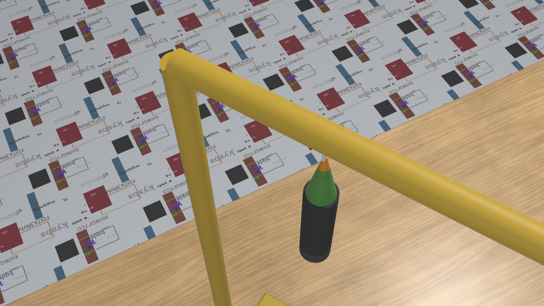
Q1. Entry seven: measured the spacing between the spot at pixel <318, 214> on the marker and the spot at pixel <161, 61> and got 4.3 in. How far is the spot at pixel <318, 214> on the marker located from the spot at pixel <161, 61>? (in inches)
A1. 4.3 in.

